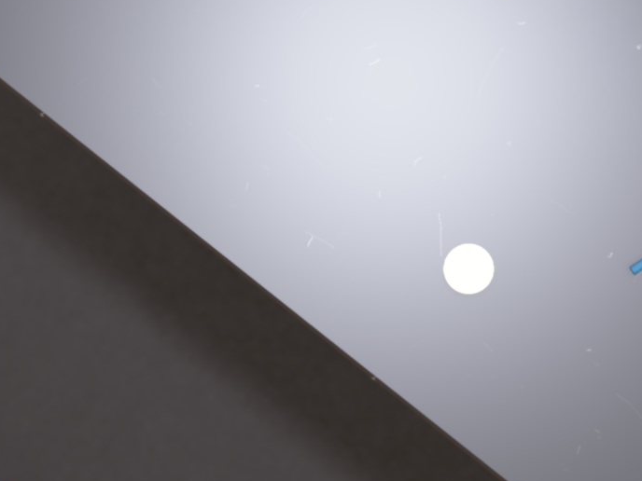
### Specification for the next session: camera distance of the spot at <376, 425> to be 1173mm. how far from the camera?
Approx. 1644mm.

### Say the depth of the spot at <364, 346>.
Approx. 927mm.

